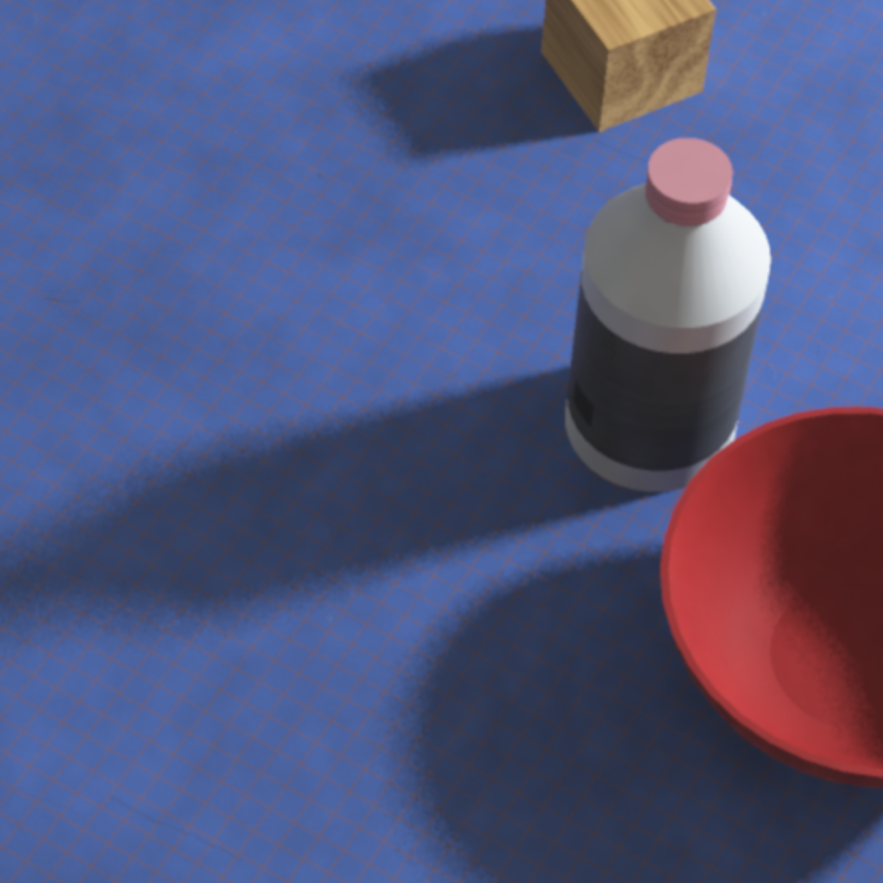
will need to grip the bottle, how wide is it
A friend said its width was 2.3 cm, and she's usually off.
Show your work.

Depth ≈ 98.9 cm
Endpoints: (577, 297), (756, 331)
Apparent span = √((756 - 577)² + (331 - 297)²) = 182 px
Focal length ≈ 2660 px
True span = depth × apparent span / focal length = 98.9 × 182 / 2660 = 6.8 cm
